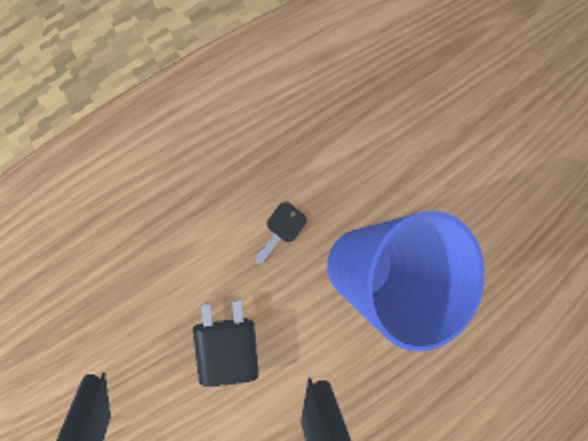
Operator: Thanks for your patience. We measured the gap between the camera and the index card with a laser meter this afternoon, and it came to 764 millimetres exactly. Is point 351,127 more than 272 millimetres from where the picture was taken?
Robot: yes
